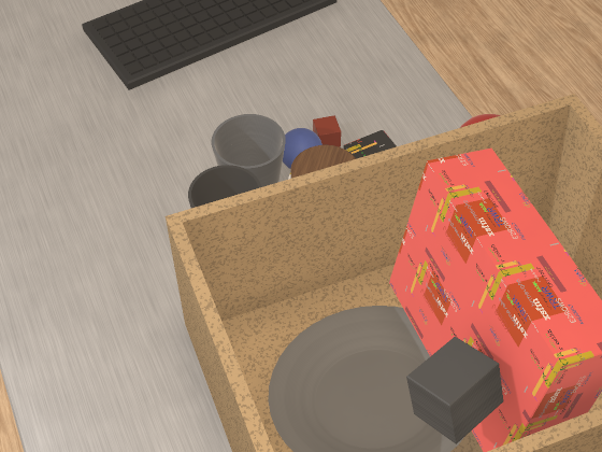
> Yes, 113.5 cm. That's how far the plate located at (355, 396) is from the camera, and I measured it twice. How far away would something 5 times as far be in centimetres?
567.5 cm
